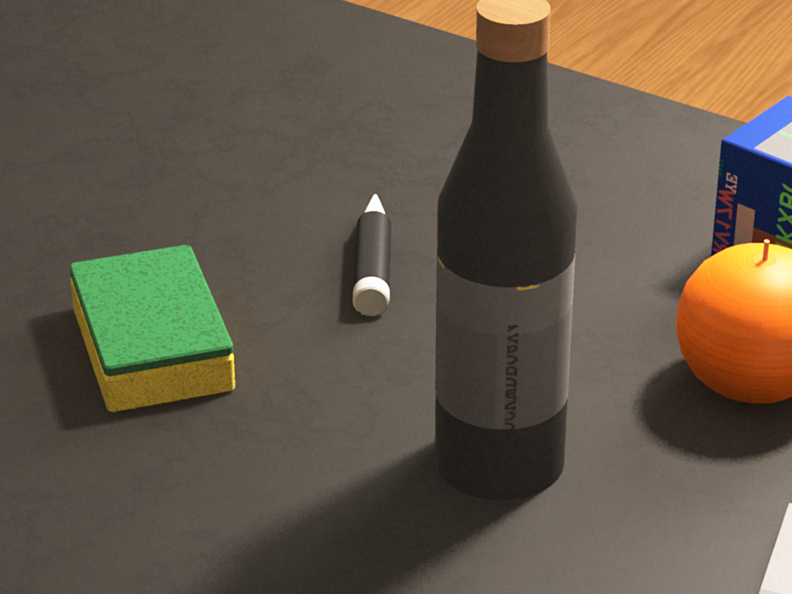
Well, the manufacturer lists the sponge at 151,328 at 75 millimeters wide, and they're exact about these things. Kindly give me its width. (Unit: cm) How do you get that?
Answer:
True size ≈ 7.5 cm (as stated)
There's nothing to calculate: the width is 7.5 cm.
